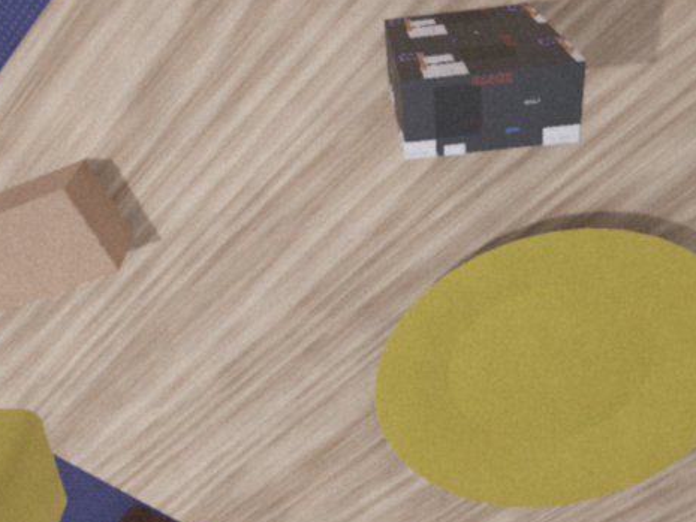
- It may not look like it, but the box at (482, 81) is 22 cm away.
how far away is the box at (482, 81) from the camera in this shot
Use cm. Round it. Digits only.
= 22
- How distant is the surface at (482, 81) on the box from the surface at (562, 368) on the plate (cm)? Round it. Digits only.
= 21
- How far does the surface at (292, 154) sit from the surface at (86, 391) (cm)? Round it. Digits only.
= 18
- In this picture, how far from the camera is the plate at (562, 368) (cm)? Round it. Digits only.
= 38
